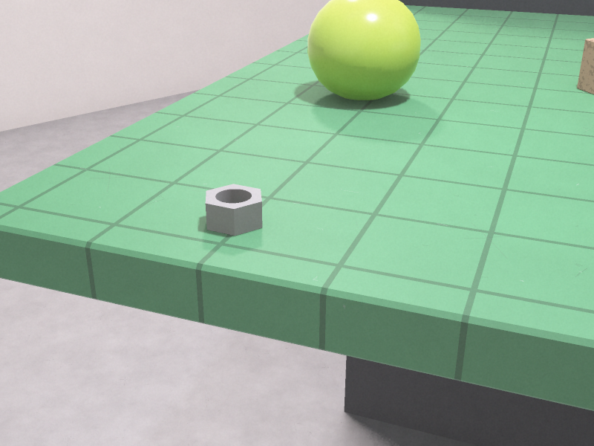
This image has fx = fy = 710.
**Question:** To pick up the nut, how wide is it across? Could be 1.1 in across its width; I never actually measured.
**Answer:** Approximately 1 in.

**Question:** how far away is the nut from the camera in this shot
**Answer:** I'd estimate 12.6 in.

